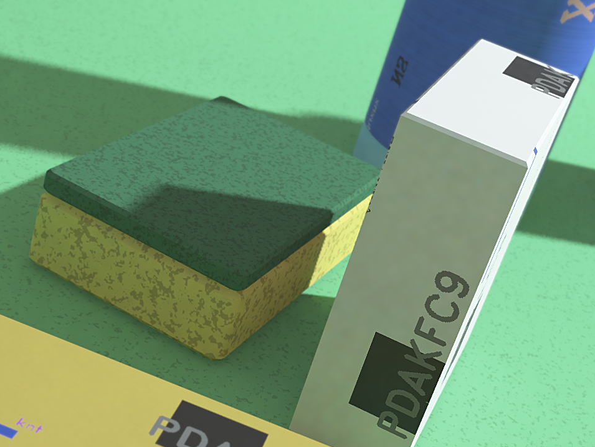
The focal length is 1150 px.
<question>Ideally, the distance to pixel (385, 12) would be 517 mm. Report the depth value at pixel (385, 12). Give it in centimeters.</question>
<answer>I'd estimate 60.2cm.</answer>
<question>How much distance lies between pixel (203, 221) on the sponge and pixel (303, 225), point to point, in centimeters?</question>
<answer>It comes to 2.8cm.</answer>
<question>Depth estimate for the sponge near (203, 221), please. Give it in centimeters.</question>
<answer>Roughly 28.5cm from the viewpoint.</answer>
